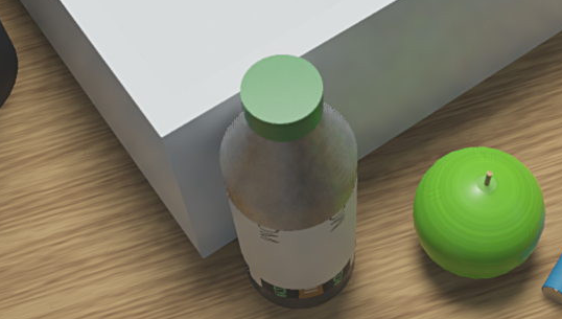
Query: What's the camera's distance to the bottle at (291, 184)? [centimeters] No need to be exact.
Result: 35 centimeters
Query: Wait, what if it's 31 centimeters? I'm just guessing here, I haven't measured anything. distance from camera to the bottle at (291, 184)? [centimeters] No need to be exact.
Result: 35 centimeters
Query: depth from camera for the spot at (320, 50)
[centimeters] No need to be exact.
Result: 39 centimeters
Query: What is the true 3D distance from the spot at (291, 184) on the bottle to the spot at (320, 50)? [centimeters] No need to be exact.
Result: 7 centimeters
